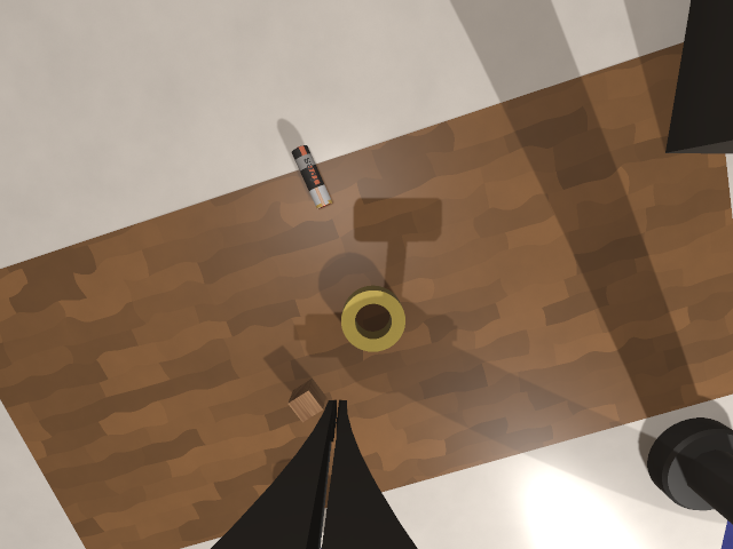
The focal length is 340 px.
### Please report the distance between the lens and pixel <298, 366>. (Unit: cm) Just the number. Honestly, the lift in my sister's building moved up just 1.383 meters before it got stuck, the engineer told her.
32

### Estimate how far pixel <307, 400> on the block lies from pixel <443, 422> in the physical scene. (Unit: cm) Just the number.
13.6

